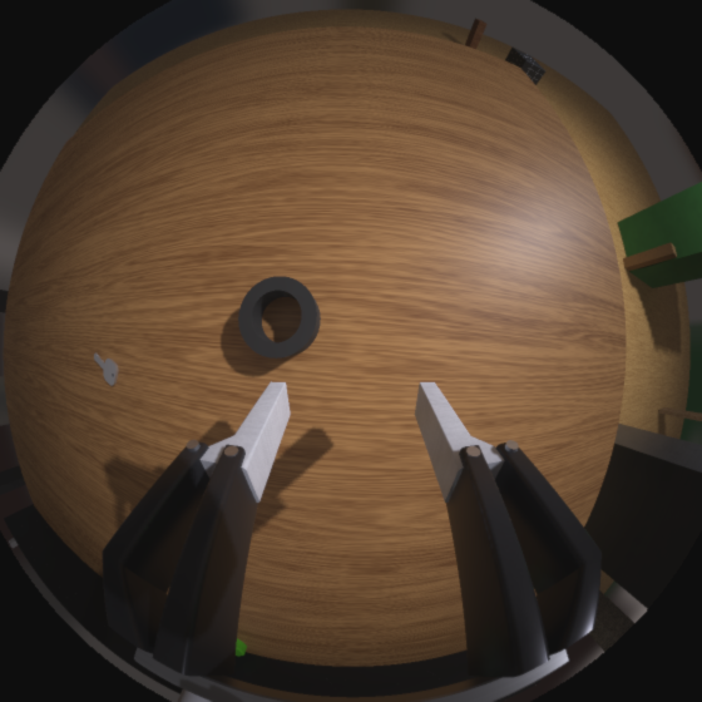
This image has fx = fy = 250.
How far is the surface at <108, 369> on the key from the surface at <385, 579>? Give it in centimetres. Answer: About 33.5 centimetres.
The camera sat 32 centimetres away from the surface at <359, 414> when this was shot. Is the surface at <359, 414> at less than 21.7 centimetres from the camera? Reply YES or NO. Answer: NO.
